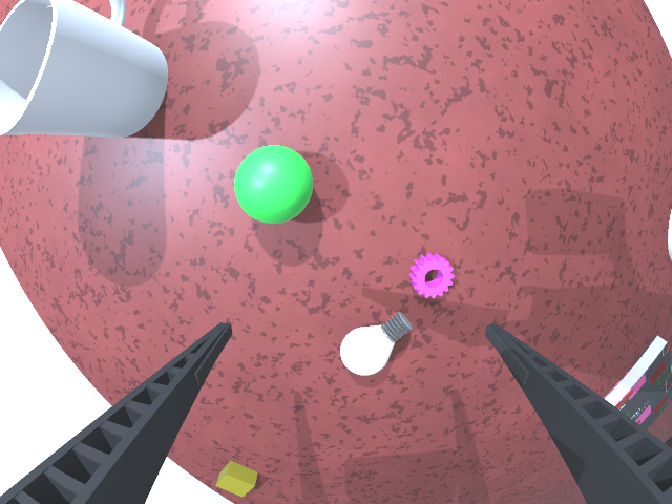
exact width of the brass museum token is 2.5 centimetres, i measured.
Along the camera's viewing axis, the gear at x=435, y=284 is 18 centimetres out.
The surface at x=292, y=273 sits 18.5 centimetres from the camera.
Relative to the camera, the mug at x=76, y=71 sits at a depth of 7.9 centimetres.
